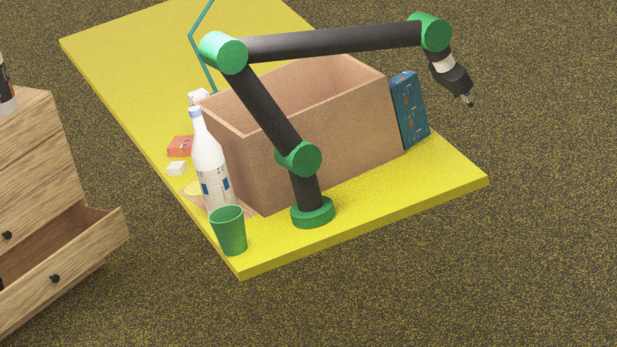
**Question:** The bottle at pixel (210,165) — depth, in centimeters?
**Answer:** 466

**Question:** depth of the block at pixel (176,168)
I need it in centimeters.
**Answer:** 502

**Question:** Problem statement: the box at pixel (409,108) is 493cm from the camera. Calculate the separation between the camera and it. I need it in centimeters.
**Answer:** 493

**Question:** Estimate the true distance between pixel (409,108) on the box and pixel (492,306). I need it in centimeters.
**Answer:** 88

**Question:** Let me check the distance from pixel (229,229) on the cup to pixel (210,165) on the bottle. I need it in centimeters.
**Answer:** 20

